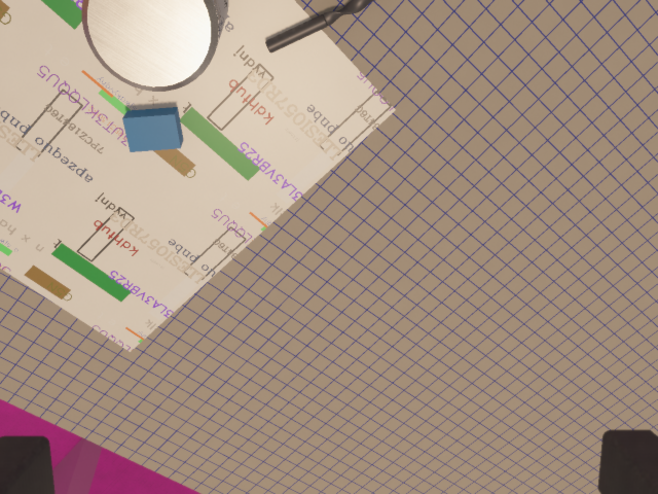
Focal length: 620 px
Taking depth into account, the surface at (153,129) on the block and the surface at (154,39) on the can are 12.7 cm apart.
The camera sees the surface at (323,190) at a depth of 51.9 cm.
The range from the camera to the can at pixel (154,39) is 34.2 cm.
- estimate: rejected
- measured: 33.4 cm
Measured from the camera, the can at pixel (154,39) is 33.4 cm away.
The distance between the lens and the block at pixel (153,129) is 45 cm.
